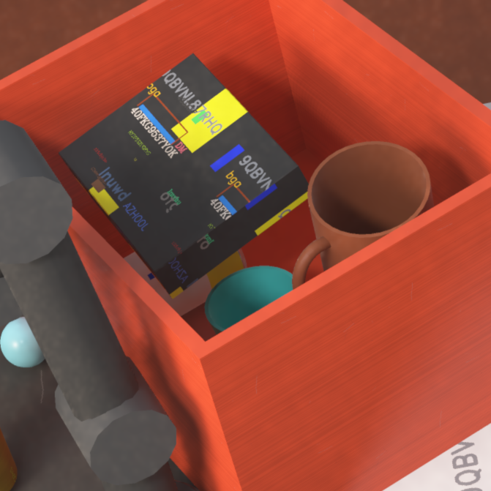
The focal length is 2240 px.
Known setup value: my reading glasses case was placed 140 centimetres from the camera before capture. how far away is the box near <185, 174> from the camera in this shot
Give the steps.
Actual span ~ 13.9 cm
Edge pixels: (114, 226), (255, 121)
Apparent span = sqrt((255 - 114)**2 + (226 - 121)**2) = 176 px
Distance = focal length * actual span / apparent span = 2240 * 13.9 / 176 = 176.9 cm
